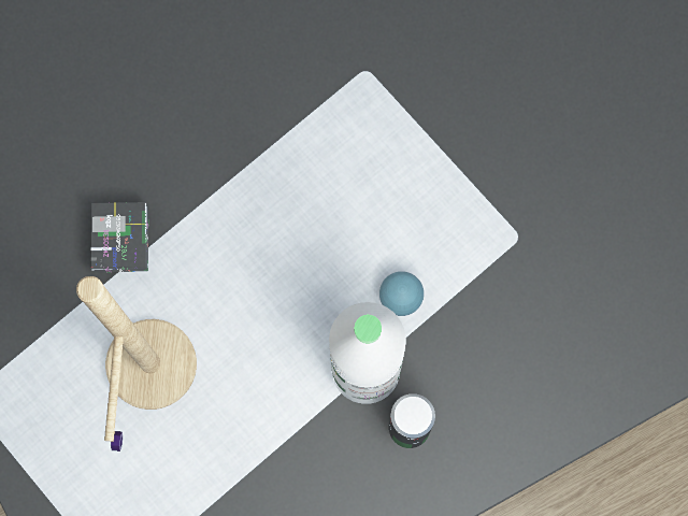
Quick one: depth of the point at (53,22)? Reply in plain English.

Relative to the camera, the point at (53,22) sits at a depth of 2.16 metres.

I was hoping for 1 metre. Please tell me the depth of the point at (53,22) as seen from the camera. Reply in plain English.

The camera is separated from the point at (53,22) by 2.16 metres.

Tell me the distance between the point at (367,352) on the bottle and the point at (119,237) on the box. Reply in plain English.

The point at (367,352) on the bottle and the point at (119,237) on the box are 0.44 metres apart.

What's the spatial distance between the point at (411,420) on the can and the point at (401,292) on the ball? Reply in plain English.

Measured in 3D, the distance from the point at (411,420) on the can to the point at (401,292) on the ball is 0.19 metres.

